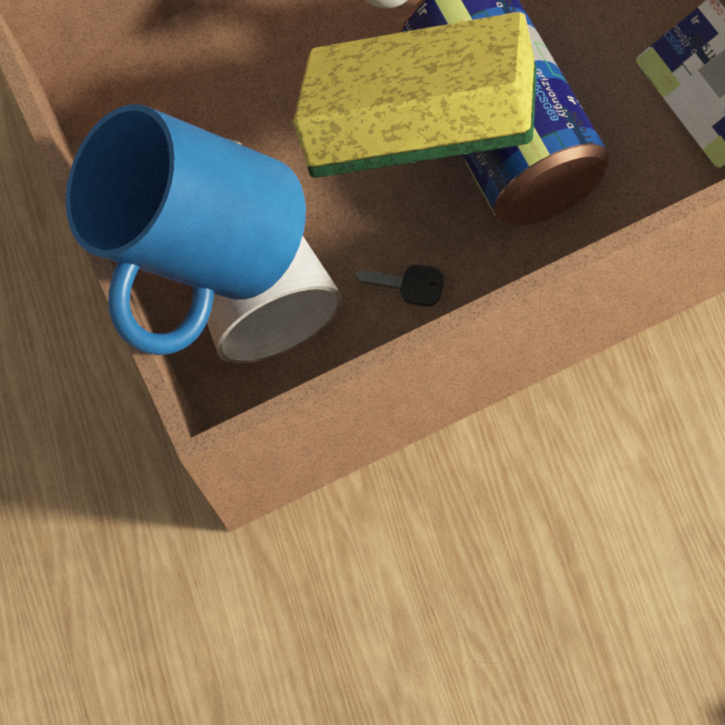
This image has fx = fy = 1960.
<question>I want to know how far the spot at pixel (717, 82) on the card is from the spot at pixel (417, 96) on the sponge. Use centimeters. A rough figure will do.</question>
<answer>19 centimetres</answer>
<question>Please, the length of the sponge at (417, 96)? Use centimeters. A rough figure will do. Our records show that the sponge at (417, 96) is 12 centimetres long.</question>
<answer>12 centimetres</answer>
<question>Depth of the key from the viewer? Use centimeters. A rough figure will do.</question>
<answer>102 centimetres</answer>
